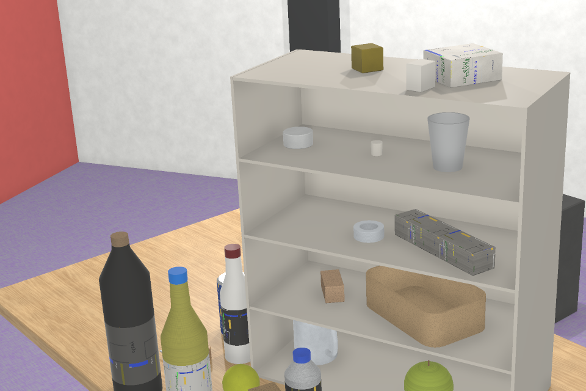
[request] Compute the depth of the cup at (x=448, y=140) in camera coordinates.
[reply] Roughly 4.7 feet
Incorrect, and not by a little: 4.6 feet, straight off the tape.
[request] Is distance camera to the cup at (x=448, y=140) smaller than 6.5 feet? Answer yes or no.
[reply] Yes
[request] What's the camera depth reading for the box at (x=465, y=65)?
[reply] Roughly 4.5 feet
